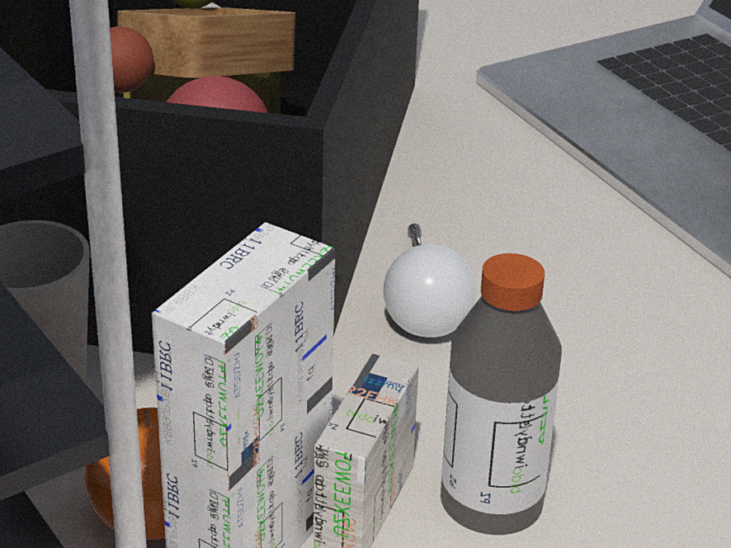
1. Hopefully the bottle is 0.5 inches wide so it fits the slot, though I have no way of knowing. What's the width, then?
2.1 inches.
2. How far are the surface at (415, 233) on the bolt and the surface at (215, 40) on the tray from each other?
7.5 inches.
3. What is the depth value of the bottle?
28.8 inches.
